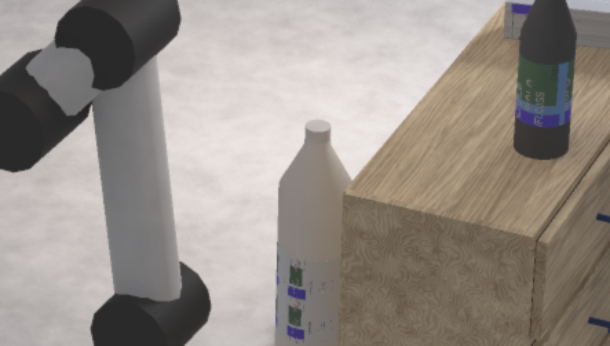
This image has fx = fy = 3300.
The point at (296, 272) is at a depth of 12.7 ft.
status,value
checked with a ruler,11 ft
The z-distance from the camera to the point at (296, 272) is 11 ft.
